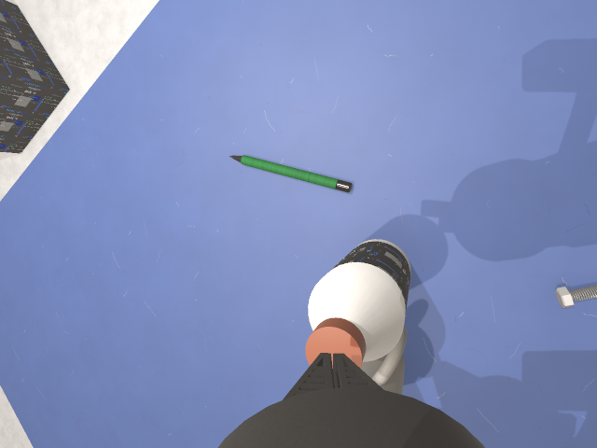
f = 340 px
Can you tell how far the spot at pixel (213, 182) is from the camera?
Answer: 409 millimeters
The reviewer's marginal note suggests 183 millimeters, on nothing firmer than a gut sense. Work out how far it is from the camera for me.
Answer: 409 millimeters
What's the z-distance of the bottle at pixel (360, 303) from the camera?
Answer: 202 millimeters
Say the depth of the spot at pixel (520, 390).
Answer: 320 millimeters
